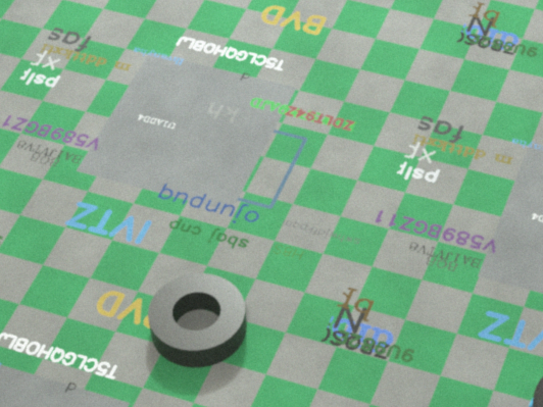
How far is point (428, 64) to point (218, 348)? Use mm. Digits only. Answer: 313
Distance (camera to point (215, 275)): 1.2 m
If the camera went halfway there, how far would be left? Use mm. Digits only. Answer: 600
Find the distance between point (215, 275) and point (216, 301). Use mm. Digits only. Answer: 21
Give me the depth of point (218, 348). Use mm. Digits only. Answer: 1164
